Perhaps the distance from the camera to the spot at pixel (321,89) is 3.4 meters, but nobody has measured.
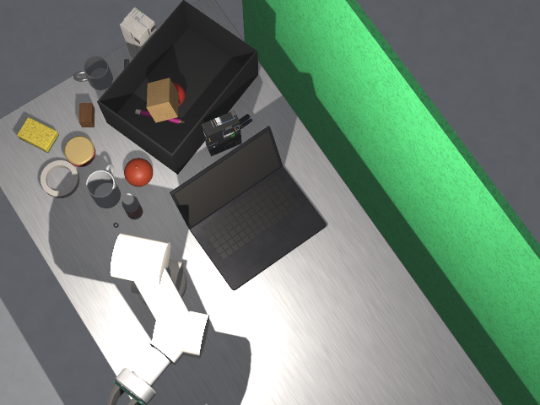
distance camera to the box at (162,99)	2.7 meters
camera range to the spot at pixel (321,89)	2.9 meters
